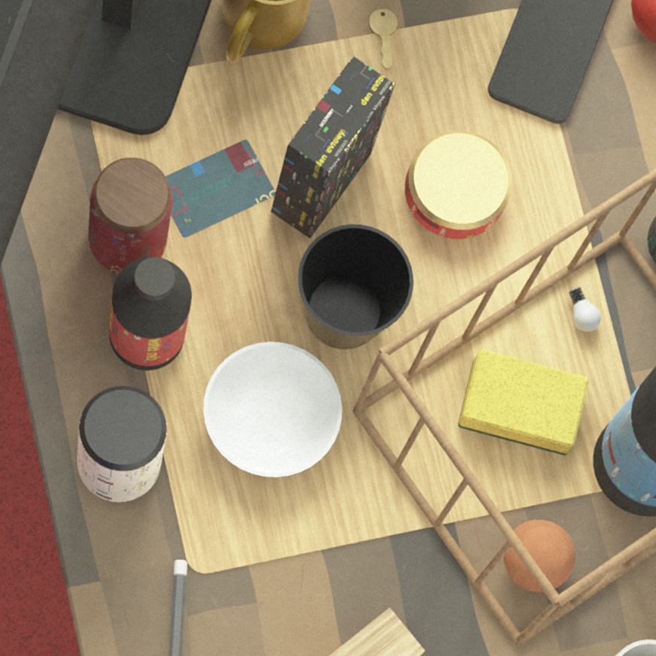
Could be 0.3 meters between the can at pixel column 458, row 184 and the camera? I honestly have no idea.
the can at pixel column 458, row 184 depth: 2.3 meters
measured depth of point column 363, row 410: 2.3 meters
